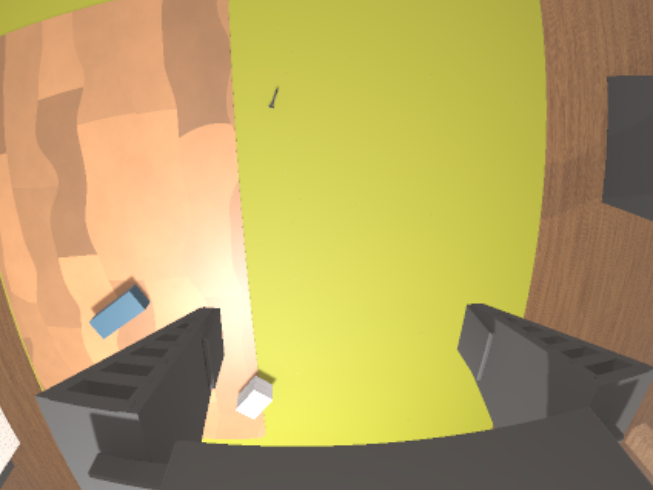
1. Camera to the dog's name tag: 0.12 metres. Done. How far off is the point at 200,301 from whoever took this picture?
0.422 metres
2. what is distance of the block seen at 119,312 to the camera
0.393 metres
